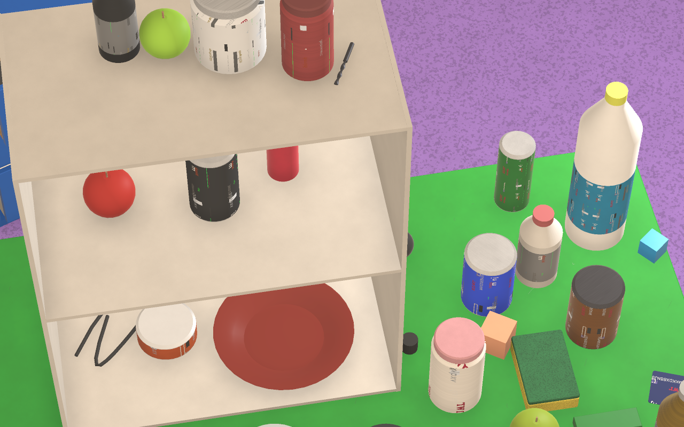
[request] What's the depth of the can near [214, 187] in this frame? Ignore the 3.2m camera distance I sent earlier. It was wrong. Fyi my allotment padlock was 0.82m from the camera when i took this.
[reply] 2.63m
